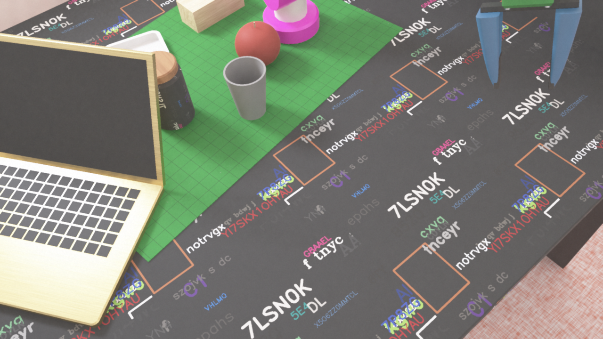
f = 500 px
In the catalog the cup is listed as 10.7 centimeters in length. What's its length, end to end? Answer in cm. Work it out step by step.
Actual span ≈ 10.7 cm (your figure)
So the length is 10.7 cm.
